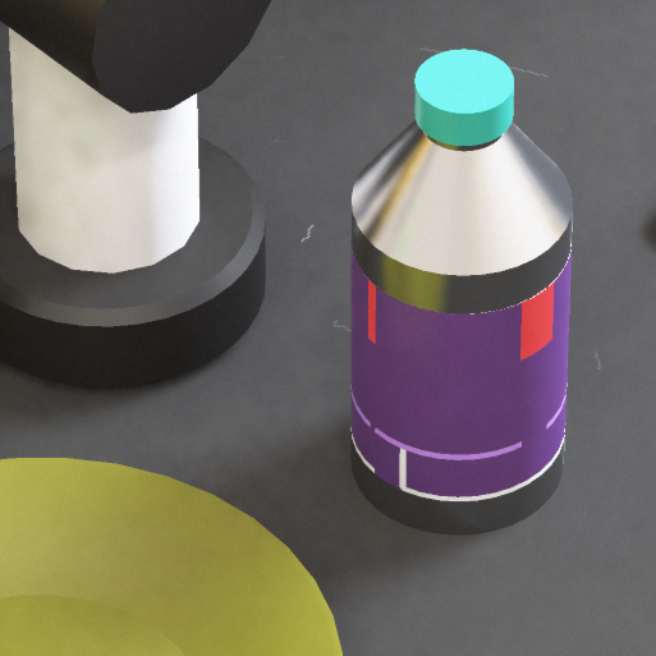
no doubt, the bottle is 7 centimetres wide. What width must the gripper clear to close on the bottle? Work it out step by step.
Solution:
True span = 7.0 cm (as stated)
There's nothing to calculate: the width is 7.0 cm.
